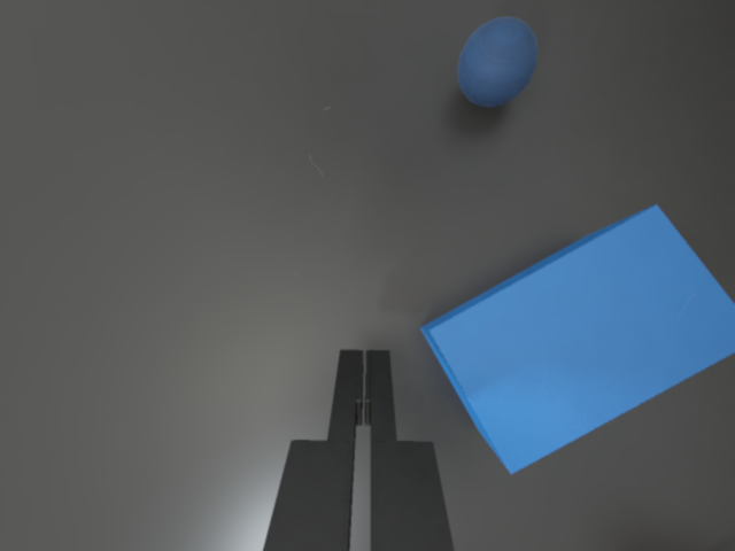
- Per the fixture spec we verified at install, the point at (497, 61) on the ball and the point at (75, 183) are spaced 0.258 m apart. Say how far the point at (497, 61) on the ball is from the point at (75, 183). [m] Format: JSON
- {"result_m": 0.258}
